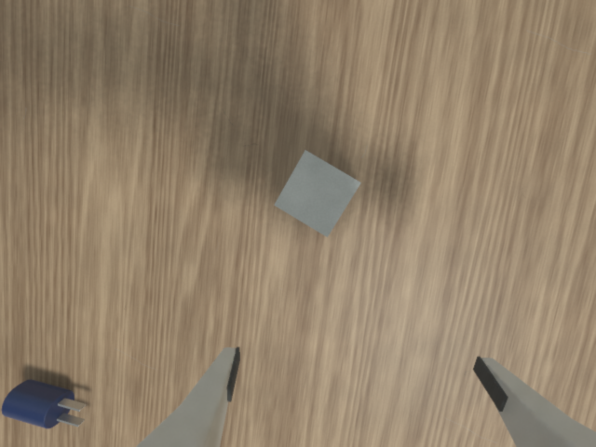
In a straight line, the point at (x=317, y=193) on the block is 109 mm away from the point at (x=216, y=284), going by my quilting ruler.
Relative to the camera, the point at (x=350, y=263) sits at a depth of 222 mm.
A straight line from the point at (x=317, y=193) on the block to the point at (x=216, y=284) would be 109 mm long.
